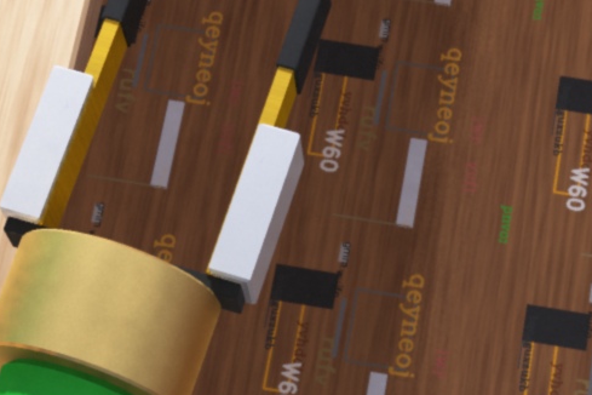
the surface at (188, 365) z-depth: 75.9 cm.
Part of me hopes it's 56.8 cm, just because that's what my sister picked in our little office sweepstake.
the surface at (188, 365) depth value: 75.9 cm.
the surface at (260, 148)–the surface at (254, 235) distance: 3.4 cm.
